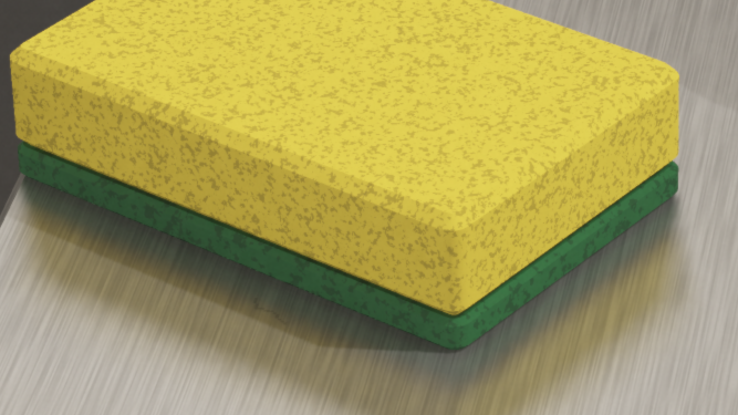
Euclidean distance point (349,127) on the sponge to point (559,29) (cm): 5
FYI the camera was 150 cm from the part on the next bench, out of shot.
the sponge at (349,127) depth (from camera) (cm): 71
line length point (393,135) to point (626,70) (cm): 4
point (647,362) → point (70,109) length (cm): 11
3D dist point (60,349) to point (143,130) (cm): 4
